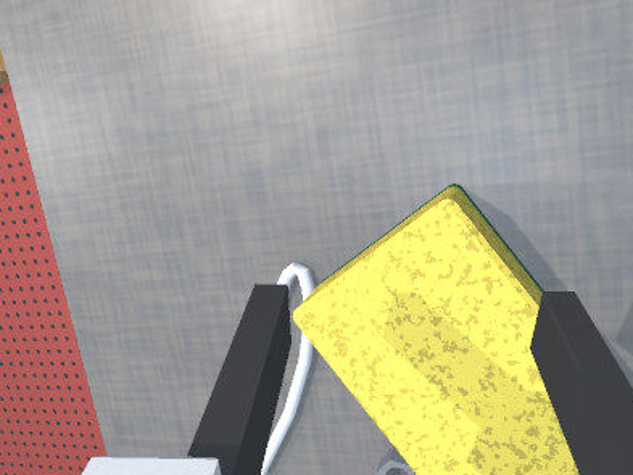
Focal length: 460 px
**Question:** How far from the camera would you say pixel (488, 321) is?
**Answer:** 14.3 centimetres

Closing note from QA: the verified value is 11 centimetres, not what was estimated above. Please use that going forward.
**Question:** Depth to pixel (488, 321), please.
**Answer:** 11 centimetres

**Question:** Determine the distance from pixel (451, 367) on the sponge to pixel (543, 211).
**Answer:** 4.9 centimetres

